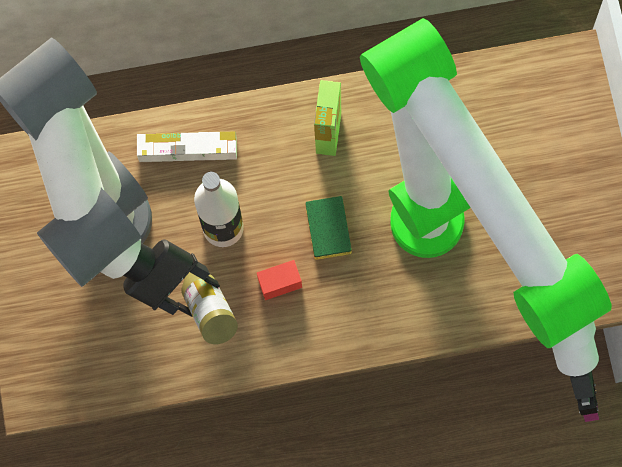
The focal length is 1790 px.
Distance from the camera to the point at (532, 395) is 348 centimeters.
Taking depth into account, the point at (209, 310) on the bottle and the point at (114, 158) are 38 centimeters apart.
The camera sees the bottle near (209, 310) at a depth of 257 centimeters.
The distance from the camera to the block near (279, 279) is 291 centimeters.
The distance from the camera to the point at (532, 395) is 348 centimeters.
